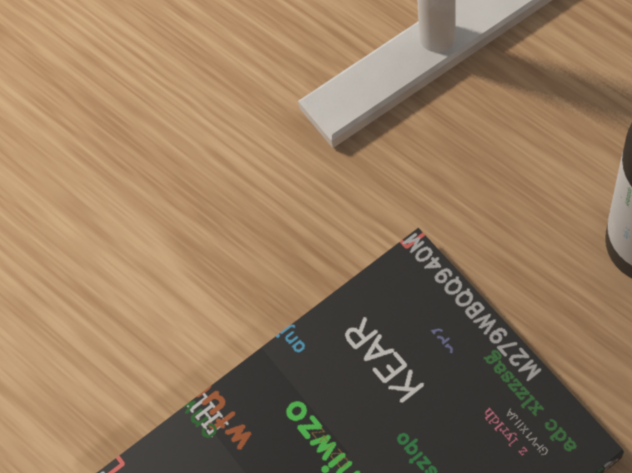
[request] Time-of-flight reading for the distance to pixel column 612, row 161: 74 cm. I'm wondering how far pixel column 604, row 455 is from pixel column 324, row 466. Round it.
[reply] 13 cm
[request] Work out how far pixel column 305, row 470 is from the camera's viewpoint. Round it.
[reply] 68 cm
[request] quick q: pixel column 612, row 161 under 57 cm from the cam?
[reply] No
